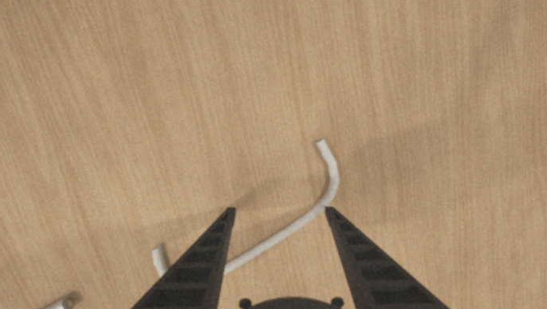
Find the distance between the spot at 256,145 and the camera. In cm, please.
18.8 centimetres

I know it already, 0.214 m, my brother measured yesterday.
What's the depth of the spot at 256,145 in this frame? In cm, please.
21.4 centimetres

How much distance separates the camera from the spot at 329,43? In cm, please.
21.1 centimetres

